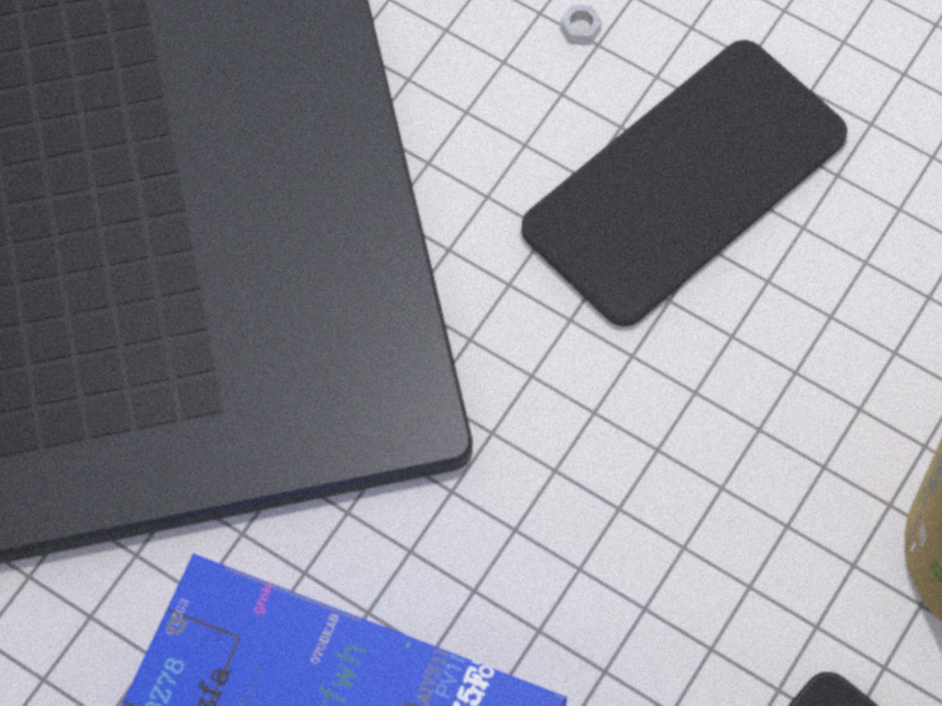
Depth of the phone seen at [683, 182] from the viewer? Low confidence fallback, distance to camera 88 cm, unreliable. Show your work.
True size ≈ 6.9 cm
Edges: (635, 123), (735, 239)
Size in pixels = √((735 - 635)² + (239 - 123)²) = 153 px
Focal length ≈ 2480 px
Distance = focal length × true size / size in pixels = 2480 × 6.9 / 153 = 111.8 cm
